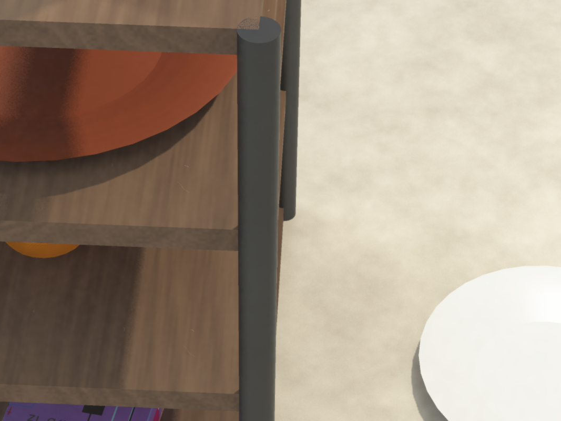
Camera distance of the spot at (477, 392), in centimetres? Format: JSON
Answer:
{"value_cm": 138.6}
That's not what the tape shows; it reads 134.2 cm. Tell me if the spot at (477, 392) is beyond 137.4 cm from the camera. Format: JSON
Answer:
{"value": false}
